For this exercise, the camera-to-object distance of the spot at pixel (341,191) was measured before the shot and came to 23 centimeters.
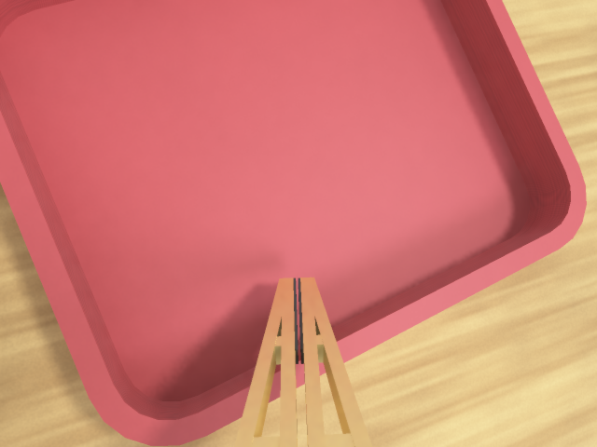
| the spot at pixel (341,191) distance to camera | 23 centimeters |
